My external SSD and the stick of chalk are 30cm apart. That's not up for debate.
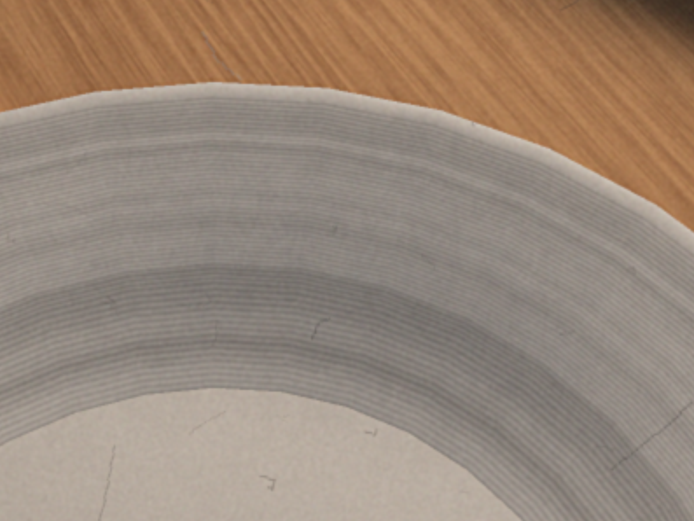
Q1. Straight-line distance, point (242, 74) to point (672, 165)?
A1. The distance is about 9.1cm.

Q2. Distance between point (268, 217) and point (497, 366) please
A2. I'd say 4.8cm.

